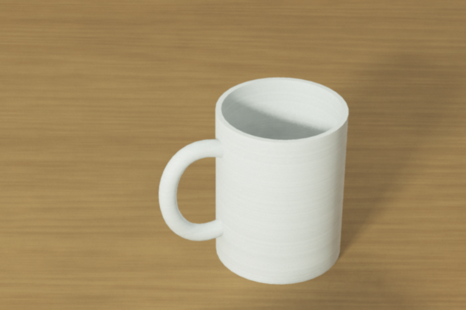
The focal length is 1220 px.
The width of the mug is 10.4 centimetres.
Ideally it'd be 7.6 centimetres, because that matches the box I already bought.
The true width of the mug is 10.4 centimetres.
